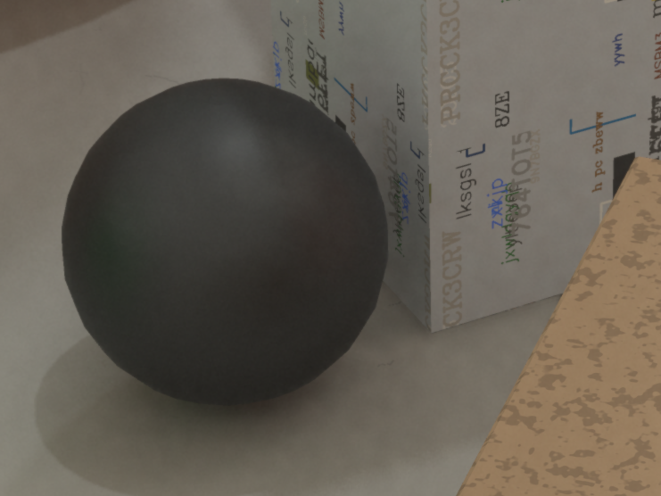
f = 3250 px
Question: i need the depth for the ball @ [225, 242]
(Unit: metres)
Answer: The depth is 0.537 meters.

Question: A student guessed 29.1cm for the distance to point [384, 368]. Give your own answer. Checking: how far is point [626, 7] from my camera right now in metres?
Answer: The camera is 0.572 meters from point [626, 7].

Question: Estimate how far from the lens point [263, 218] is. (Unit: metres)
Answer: Point [263, 218] sits about 0.538 meters away.

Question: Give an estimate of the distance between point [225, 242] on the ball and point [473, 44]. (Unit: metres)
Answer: Around 0.059 meters.

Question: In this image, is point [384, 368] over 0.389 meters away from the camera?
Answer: yep

